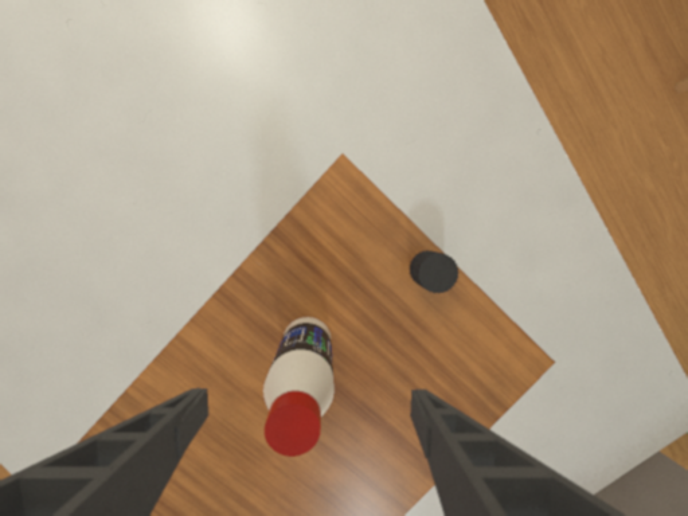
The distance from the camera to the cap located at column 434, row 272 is 24.4 cm.
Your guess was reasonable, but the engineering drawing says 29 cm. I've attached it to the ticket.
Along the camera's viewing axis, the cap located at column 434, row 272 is 29 cm out.
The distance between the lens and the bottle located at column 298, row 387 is 20 cm.
